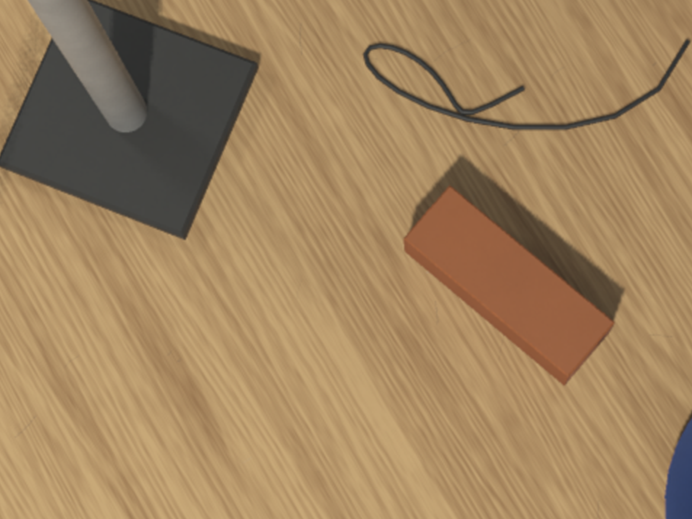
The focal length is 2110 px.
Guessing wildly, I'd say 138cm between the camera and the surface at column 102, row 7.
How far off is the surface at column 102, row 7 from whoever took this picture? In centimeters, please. About 118.3 cm
